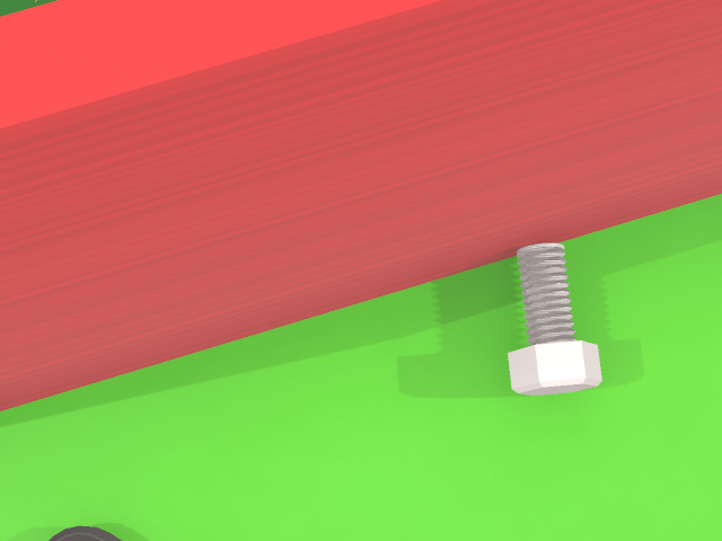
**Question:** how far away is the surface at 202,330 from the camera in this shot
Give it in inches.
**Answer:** approx. 11.5 inches

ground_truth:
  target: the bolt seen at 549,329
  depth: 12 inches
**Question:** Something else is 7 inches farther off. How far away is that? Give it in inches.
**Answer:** 19 inches

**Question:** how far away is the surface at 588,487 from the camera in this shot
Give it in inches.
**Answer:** approx. 12.2 inches

